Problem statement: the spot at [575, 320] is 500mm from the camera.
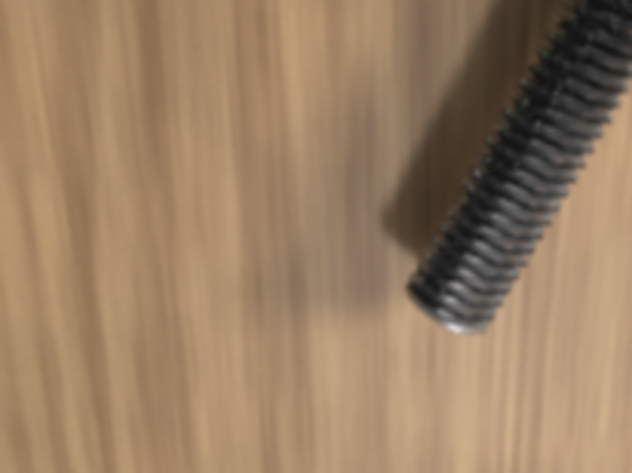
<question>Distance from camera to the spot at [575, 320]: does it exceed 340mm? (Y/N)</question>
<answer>Y</answer>
